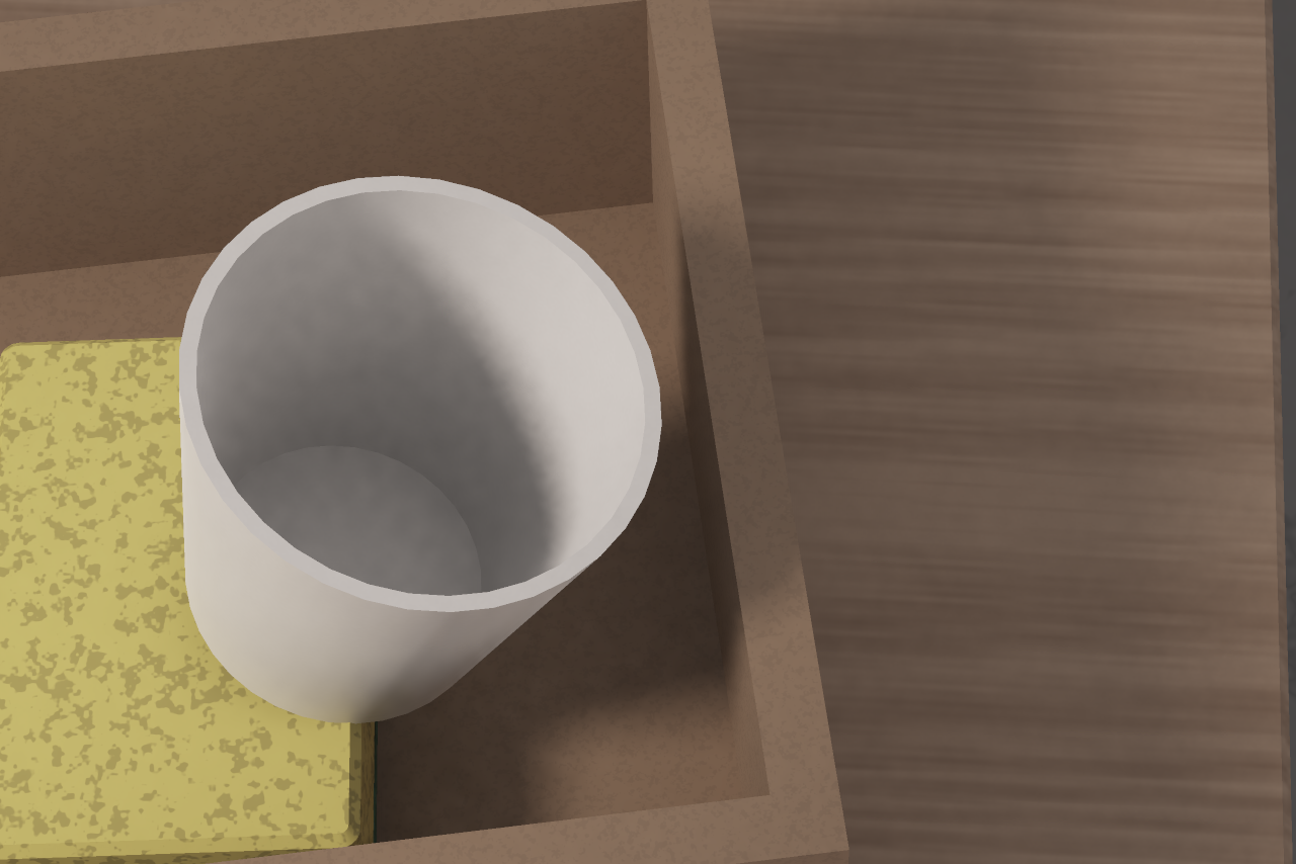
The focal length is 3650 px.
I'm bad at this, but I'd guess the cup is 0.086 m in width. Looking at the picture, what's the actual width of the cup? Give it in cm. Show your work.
Depth: about 63.1 cm
Endpoints: (181, 456), (658, 440)
Apparent size = sqrt((658 - 181)^2 + (456 - 440)^2) = 477 px
True size = depth * apparent size / focal length = 63.1 * 477 / 3650 = 8.2 cm
